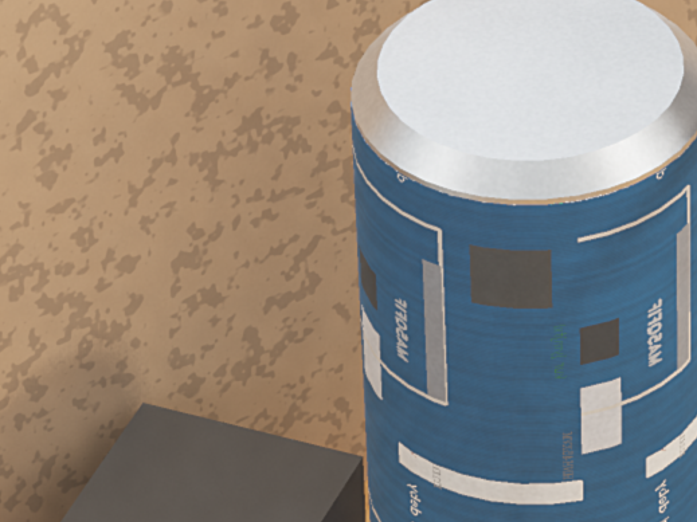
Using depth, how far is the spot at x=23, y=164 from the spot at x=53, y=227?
Approx. 0.015m
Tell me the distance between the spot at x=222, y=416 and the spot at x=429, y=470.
Approx. 0.091m
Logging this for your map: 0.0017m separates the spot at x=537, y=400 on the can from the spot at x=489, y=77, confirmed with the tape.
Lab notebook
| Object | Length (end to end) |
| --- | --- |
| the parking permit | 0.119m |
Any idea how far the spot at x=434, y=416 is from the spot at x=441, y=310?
Approx. 0.021m
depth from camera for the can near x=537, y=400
Approx. 0.952m
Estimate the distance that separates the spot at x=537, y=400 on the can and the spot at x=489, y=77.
Roughly 0.049m. The 0.0017m figure must have the wrong number or unit.
